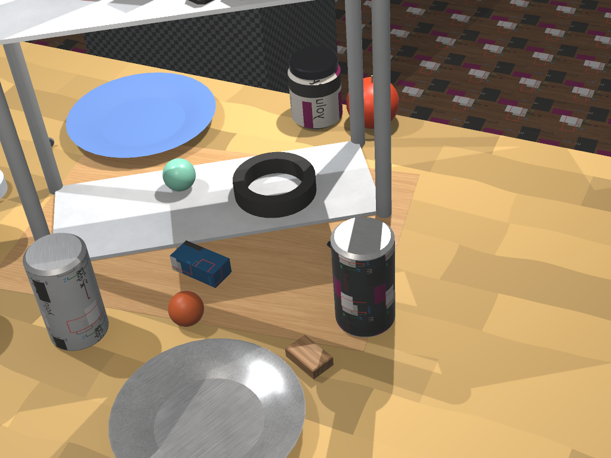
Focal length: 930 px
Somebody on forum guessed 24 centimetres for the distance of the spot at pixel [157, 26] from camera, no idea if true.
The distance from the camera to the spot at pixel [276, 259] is 111.6 centimetres.
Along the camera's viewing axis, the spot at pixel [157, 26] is 252.4 centimetres out.
